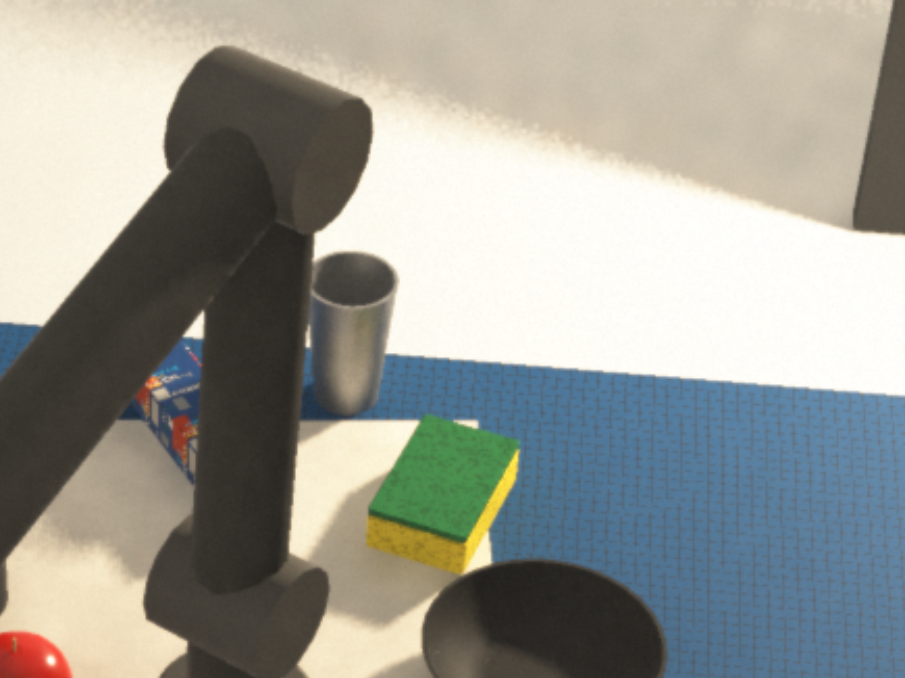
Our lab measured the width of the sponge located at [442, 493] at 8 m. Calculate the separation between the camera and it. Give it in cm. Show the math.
8 m can't be right, so I'll go by the picture.
True span ≈ 7.8 cm
Opposite edges: (393, 466), (491, 520)
Span in pixels = √((491 − 393)² + (520 − 466)²) = 112 px
Focal length ≈ 3050 px
Distance from the camera = focal length × true span ÷ span in pixels = 3050 × 7.8 ÷ 112 = 212.4 cm
